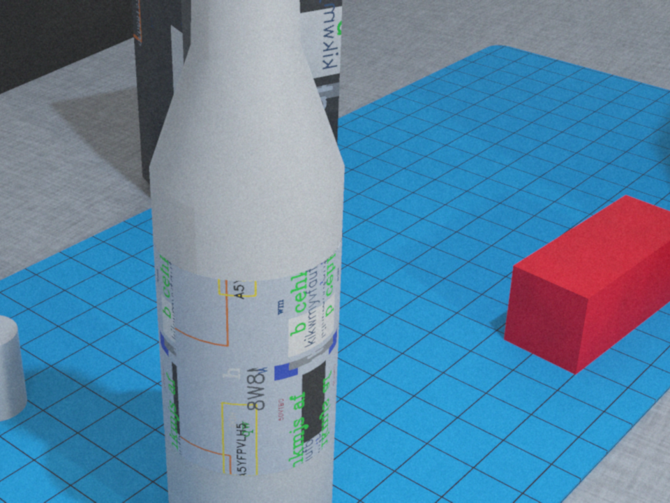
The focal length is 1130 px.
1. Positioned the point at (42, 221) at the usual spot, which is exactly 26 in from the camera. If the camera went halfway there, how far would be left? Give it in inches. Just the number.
13
